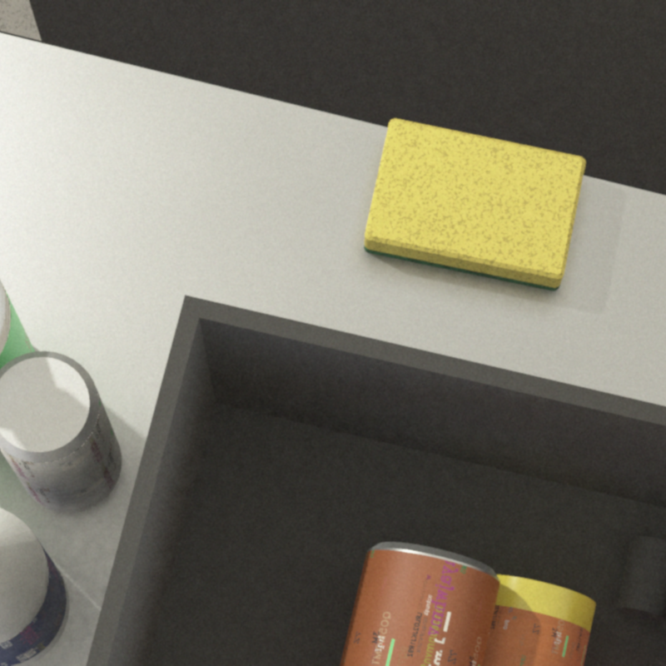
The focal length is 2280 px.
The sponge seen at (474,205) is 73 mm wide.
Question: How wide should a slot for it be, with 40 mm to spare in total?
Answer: 113 mm

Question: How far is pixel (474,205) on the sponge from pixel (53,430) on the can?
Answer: 273 mm

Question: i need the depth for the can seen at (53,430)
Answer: 1049 mm

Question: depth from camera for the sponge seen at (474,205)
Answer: 1198 mm

